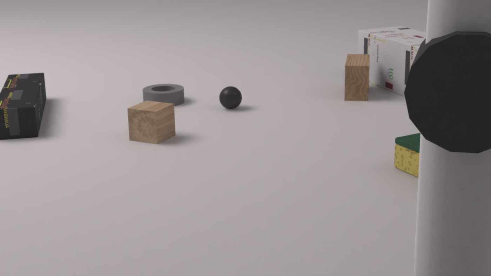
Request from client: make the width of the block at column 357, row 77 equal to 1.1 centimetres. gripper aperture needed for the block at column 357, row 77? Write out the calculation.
Depth ≈ 103.4 cm
Edges: (344, 77), (369, 77)
Size in the image = 369 − 344 = 25 px
Focal length ≈ 780 px
True size = depth × size in the image ÷ focal length = 103.4 × 25 ÷ 780 = 3.3 cm
